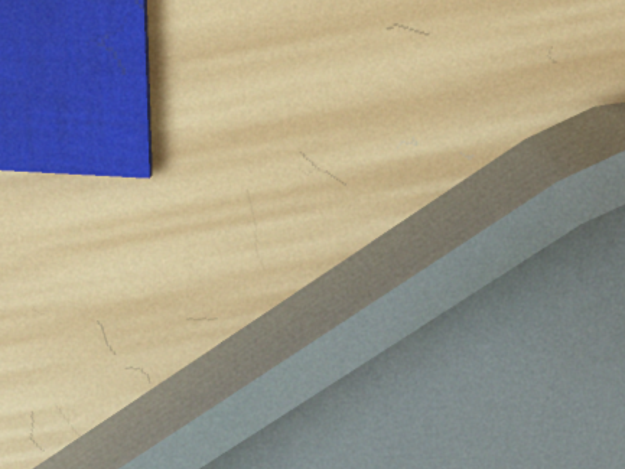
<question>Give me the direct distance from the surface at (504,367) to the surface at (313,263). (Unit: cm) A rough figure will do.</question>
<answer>3</answer>
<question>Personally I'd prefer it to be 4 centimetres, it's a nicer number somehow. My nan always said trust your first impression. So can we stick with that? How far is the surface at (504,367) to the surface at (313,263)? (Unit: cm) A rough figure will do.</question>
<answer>3</answer>
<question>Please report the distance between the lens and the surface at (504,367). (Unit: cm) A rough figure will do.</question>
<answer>13</answer>
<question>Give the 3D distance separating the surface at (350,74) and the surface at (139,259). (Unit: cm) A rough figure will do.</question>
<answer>4</answer>
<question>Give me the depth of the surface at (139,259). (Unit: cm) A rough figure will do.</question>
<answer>13</answer>
